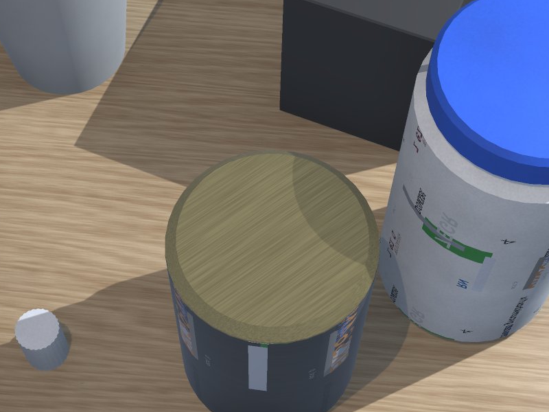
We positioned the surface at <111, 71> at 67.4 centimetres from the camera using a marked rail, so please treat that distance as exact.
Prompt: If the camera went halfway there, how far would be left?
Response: 33.7 centimetres.

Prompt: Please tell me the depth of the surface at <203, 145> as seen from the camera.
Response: About 65.5 centimetres.

